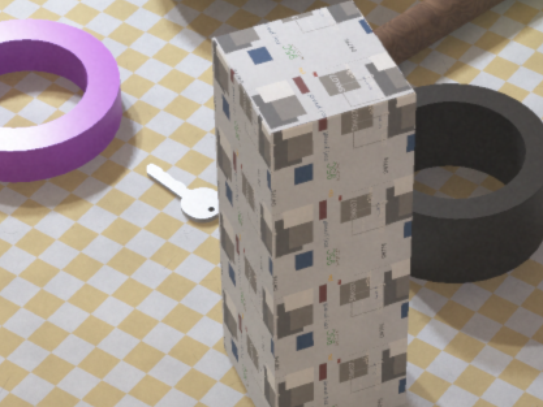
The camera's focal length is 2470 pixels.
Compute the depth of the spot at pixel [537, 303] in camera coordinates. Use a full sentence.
Seen from the camera, the spot at pixel [537, 303] lies at a depth of 129.2 cm.

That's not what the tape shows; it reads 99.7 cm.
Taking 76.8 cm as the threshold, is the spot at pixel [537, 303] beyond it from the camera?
yes

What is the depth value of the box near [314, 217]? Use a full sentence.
The camera depth at the box near [314, 217] is 86.8 cm.

